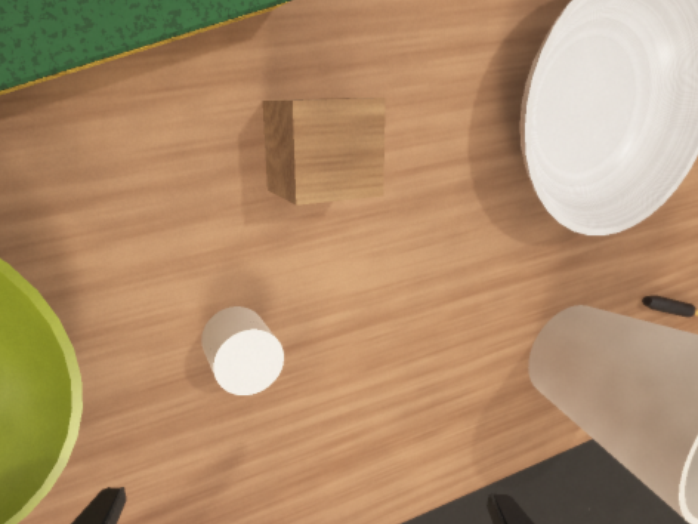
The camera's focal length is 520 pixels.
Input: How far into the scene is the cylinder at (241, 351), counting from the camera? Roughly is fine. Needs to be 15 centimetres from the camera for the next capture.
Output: 18 centimetres
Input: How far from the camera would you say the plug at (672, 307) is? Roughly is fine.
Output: 31 centimetres
